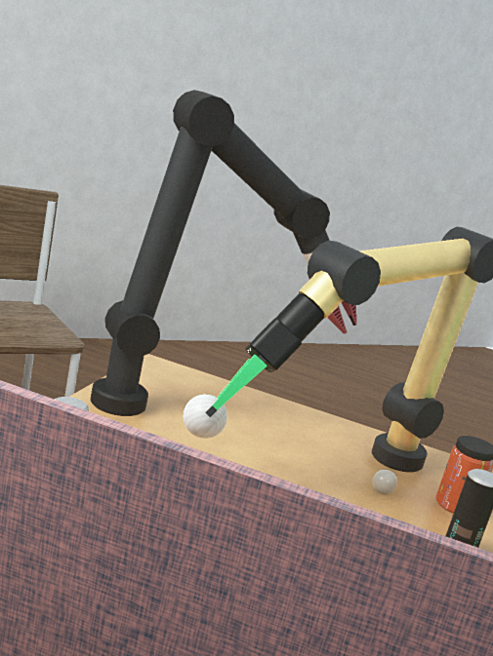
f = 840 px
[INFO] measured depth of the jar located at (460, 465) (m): 1.393
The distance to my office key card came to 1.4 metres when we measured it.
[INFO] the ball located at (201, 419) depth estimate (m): 1.232
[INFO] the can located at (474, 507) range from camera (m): 1.244
